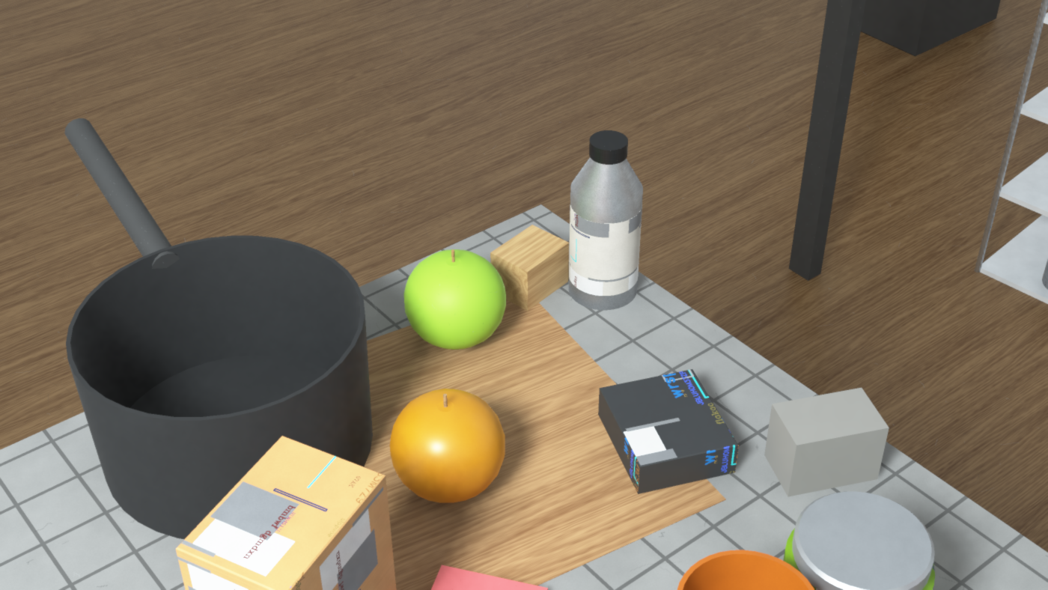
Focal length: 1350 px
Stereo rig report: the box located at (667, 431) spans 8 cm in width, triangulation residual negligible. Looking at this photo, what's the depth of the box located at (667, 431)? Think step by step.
Real size ~ 8.0 cm (given)
Edges: (612, 442), (722, 418)
Size in the image = sqrt((722 - 612)**2 + (442 - 418)**2) = 113 px
Depth = focal length * real size / size in the image = 1350 * 8.0 / 113 = 95.6 cm
